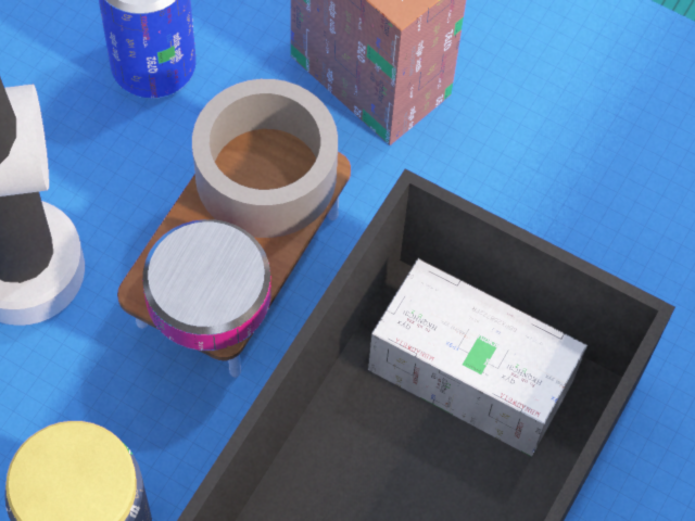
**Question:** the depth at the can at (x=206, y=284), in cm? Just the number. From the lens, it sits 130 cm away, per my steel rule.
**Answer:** 130

